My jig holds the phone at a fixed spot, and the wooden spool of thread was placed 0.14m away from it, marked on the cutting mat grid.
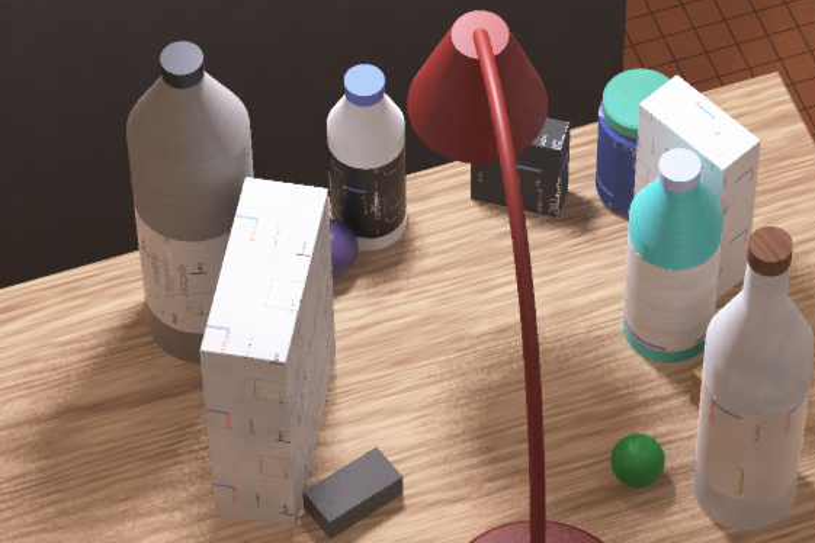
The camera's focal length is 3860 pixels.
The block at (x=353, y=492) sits 2.81m from the camera.
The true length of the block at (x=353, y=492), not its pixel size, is 0.07m.
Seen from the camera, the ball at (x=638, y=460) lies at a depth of 2.81m.
